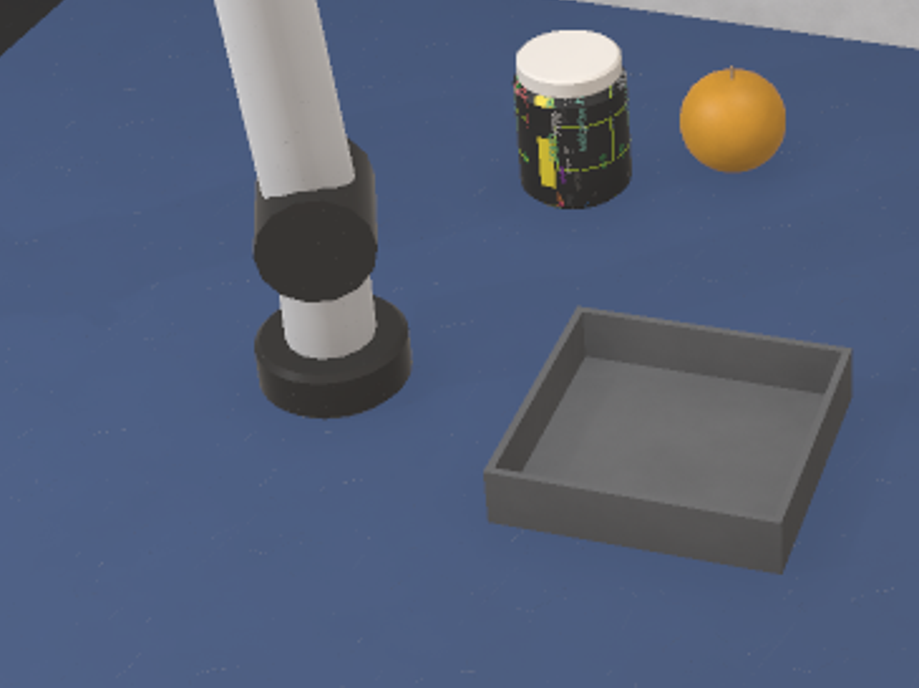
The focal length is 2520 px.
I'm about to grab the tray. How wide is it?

0.19 metres

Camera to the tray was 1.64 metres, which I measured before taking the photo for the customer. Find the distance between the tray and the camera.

1.64 metres

